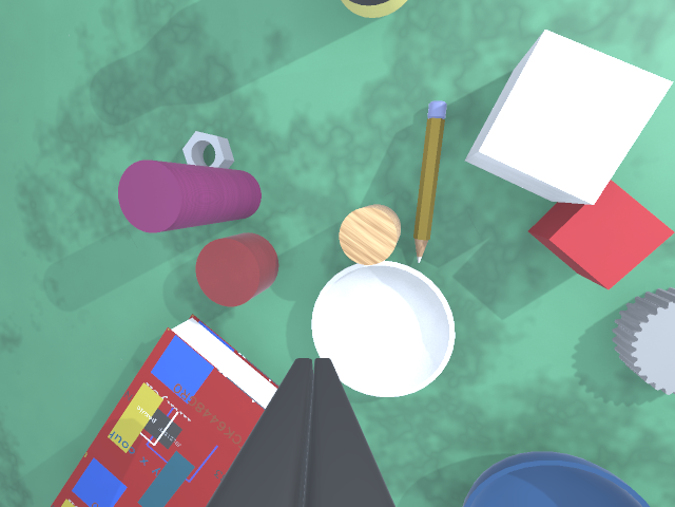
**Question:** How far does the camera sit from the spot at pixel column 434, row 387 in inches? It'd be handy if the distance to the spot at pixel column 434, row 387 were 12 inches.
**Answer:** 9.6 inches

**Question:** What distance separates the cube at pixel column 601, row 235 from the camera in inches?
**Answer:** 6.9 inches

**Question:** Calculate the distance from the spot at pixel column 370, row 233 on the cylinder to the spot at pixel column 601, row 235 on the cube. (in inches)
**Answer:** 4.3 inches

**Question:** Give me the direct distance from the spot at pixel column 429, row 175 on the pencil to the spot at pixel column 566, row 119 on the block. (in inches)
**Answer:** 2.9 inches

